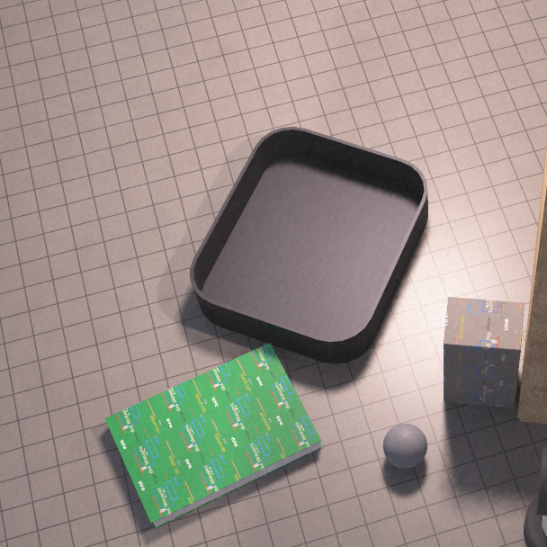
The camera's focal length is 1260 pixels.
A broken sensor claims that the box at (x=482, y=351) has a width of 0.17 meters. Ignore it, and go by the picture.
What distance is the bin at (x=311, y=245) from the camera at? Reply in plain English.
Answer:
It's roughly 1.78 meters from the lens.
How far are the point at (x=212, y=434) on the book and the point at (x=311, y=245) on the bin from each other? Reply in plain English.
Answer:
0.32 meters or so.
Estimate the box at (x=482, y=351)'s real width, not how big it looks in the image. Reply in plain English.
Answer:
I'd estimate 0.09 meters.
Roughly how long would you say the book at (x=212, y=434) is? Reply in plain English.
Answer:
Roughly 0.23 meters.
